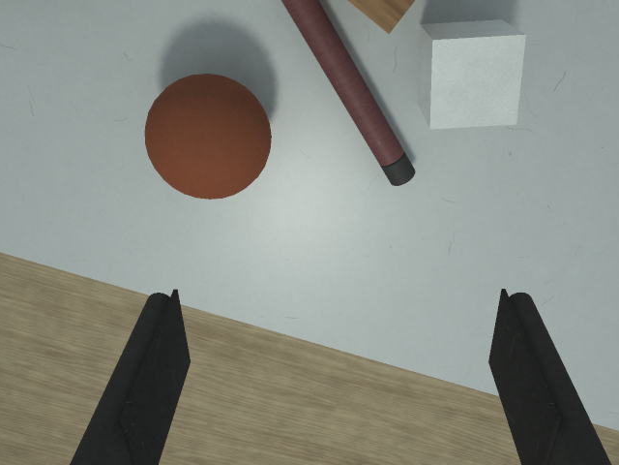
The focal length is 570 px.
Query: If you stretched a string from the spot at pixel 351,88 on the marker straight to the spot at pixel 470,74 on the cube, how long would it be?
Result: 5.6cm
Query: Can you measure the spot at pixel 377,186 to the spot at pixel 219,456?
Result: 134.1cm
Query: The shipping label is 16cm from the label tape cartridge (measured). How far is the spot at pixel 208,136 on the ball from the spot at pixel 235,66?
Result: 5.7cm
